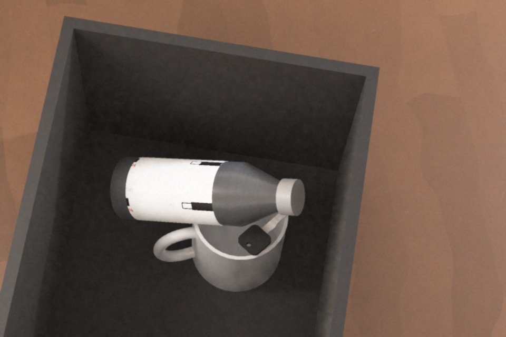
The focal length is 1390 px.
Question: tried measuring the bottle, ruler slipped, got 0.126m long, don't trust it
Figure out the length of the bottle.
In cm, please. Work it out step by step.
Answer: Depth ≈ 115.9 cm
Opposite edges: (110, 186), (304, 198)
Apparent size = sqrt((304 - 110)^2 + (198 - 186)^2) = 194 px
Real size = depth * apparent size / focal length = 115.9 * 194 / 1390 = 16.2 cm
